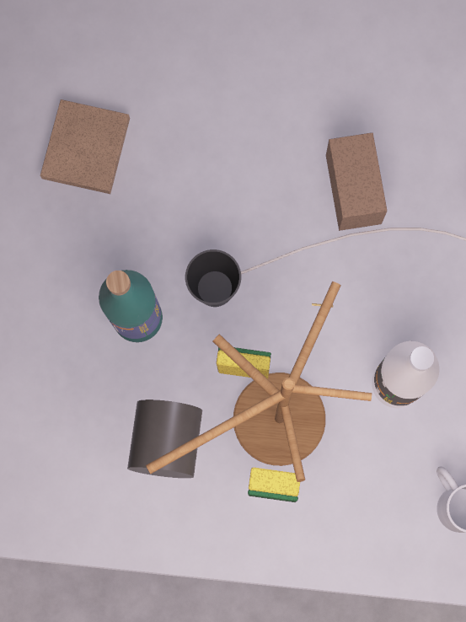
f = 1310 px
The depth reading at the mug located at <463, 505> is 1.95 m.
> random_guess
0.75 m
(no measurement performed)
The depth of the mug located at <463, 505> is 1.95 m.
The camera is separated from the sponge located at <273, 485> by 1.68 m.
